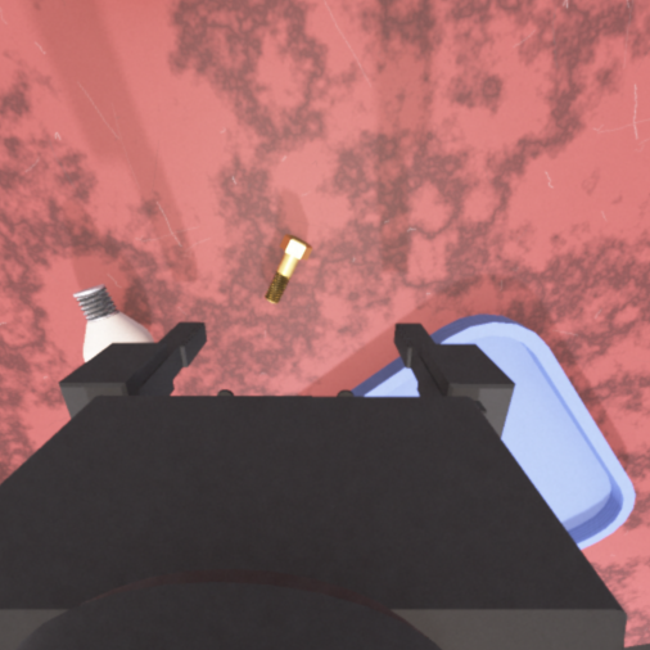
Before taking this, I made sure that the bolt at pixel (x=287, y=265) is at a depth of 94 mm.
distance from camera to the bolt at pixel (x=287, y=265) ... 94 mm.
